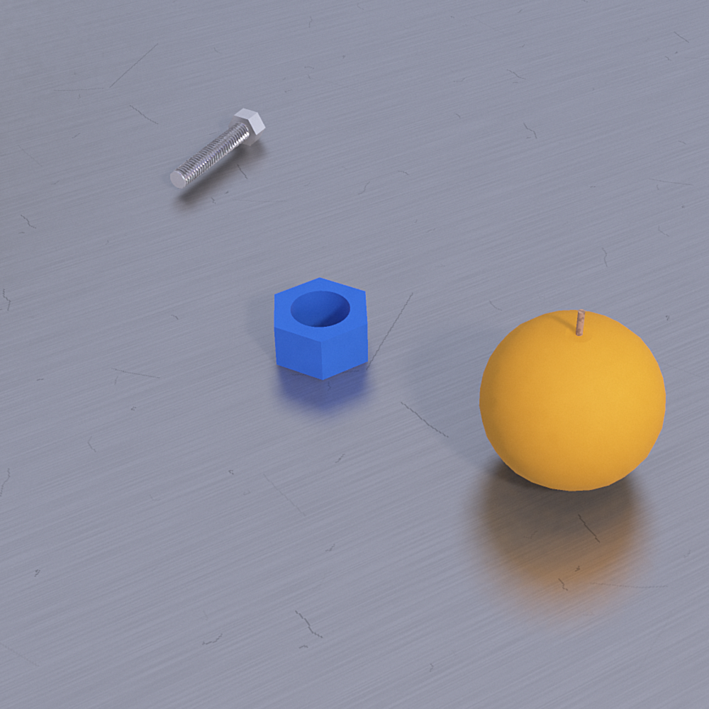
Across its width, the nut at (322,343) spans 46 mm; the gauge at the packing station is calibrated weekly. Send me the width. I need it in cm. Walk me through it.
Real size ≈ 4.6 cm (given)
No estimate is needed, so the answer is 4.6 cm.
